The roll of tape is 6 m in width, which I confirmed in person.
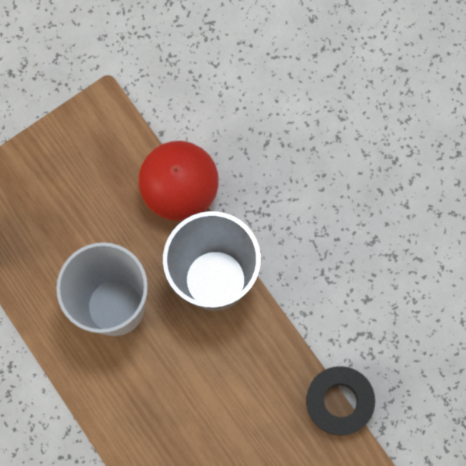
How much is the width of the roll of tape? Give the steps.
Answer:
6 m can't be right, so I'll go by the picture.
Distance ≈ 113.5 cm
Edges: (306, 400), (374, 400)
Apparent span = 374 − 306 = 68 px
Focal length ≈ 1190 px
Real span = distance × apparent span ÷ focal length = 113.5 × 68 ÷ 1190 = 6.5 cm
